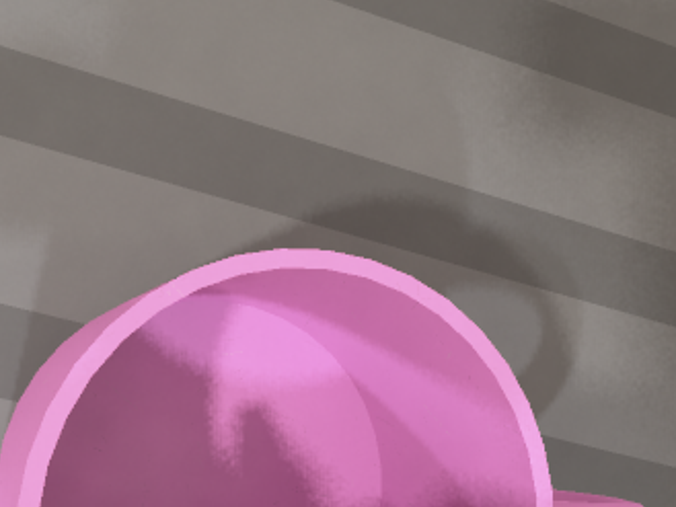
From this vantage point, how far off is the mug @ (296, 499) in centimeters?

About 25.2 cm.

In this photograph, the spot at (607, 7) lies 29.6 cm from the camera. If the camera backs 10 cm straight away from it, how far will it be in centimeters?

39.6 cm.

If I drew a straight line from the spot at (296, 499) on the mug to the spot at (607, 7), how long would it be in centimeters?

About 14.7 cm.

